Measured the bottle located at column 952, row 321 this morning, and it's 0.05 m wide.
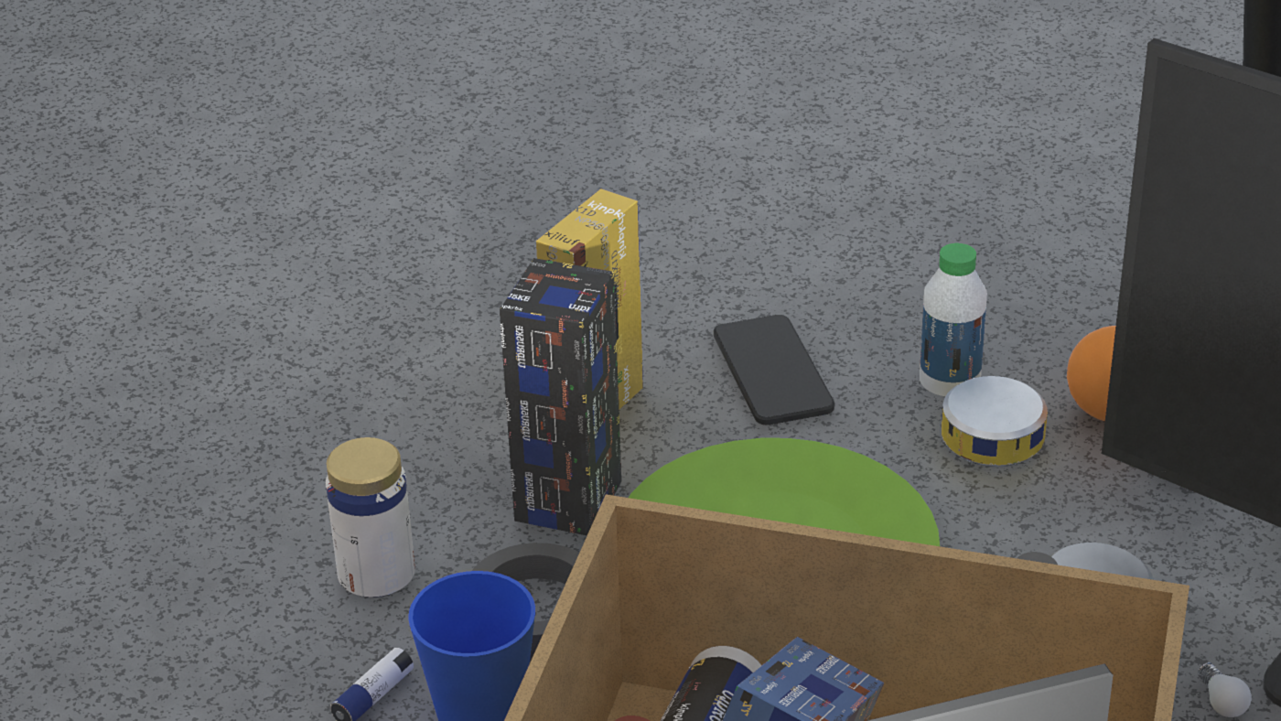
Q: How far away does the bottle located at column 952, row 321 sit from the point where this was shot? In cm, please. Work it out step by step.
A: Real size ≈ 5.0 cm (from the question)
Edge pixels: (922, 317), (984, 321)
Apparent size = √((984 − 922)² + (321 − 317)²) = 62 px
Focal length ≈ 2410 px
Depth = focal length × real size ÷ apparent size = 2410 × 5.0 ÷ 62 = 194.4 cm
